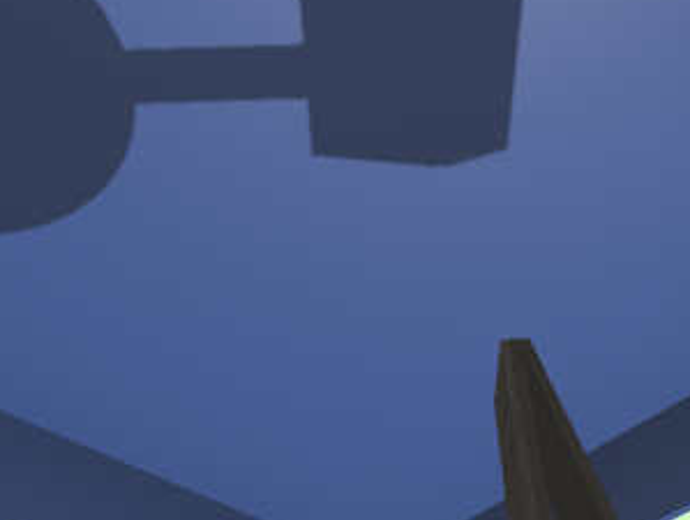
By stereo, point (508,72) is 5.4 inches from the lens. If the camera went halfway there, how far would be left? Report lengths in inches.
2.7 inches
